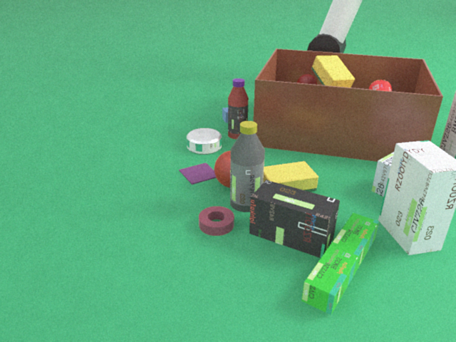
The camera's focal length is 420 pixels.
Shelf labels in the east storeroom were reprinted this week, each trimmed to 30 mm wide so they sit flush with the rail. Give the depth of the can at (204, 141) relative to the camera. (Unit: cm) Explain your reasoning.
Actual span ≈ 8.2 cm
Endpoints: (187, 141), (221, 141)
Apparent span = 221 - 187 = 34 px
Distance = focal length * actual span / apparent span = 420 * 8.2 / 34 = 101.3 cm
